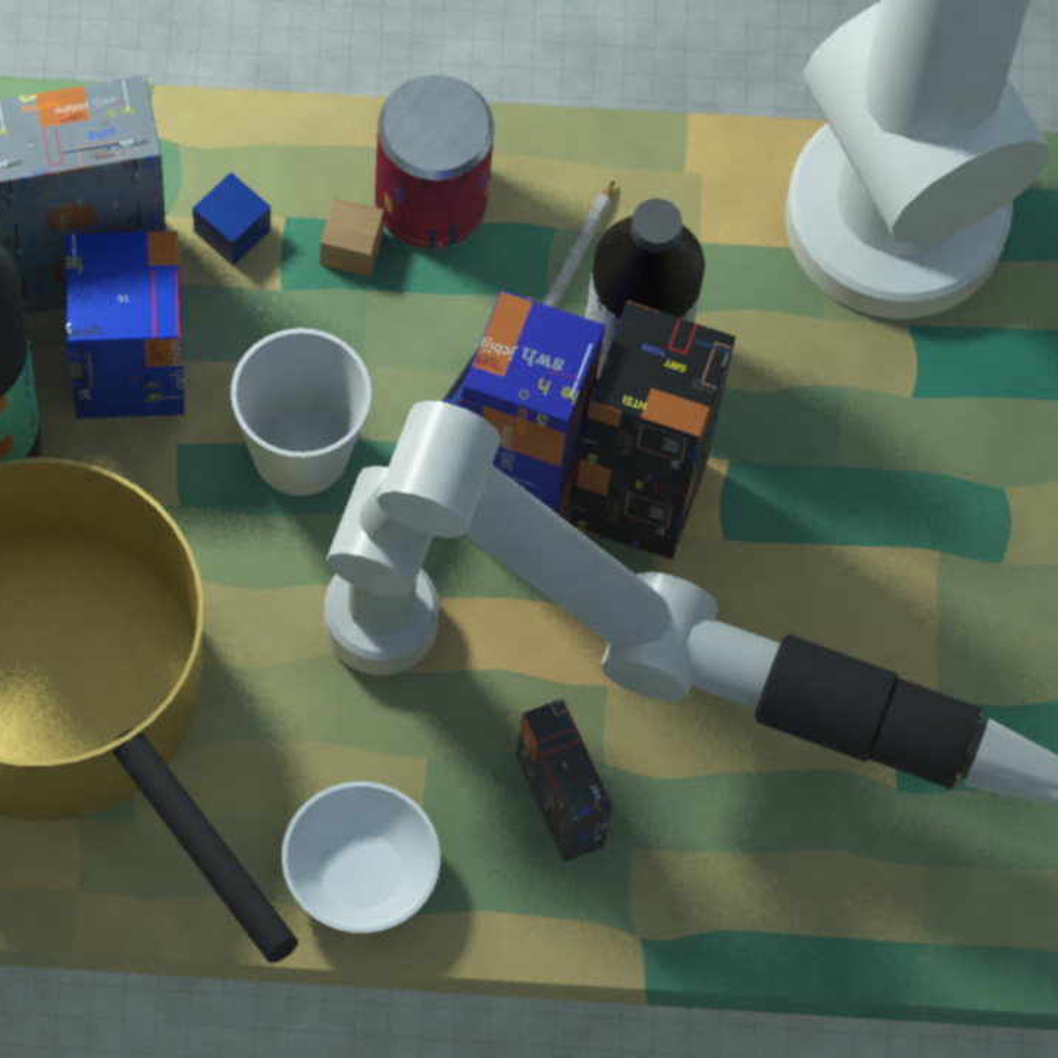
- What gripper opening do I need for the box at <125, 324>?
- 7 centimetres
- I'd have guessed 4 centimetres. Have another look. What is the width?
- 7 centimetres
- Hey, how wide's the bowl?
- 10 centimetres
